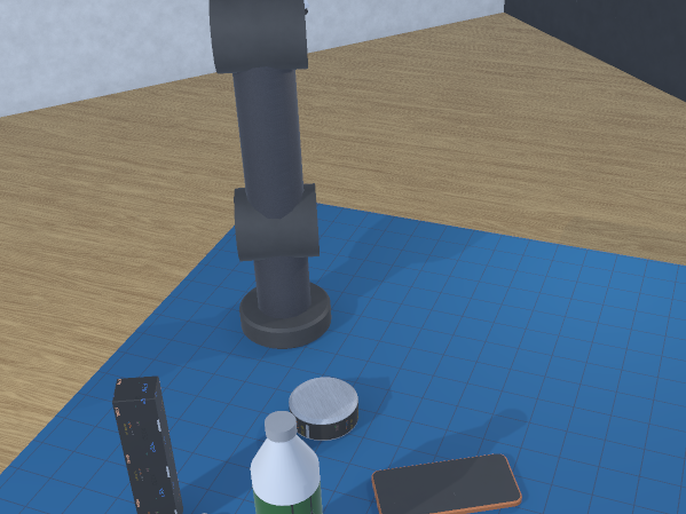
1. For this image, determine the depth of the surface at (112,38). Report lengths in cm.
406
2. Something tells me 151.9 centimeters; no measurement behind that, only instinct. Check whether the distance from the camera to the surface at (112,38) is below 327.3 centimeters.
No.
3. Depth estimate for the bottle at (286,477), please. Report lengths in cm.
90.4
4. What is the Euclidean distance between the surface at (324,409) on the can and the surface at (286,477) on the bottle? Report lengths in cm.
24.5
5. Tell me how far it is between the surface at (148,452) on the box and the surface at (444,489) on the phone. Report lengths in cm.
33.3
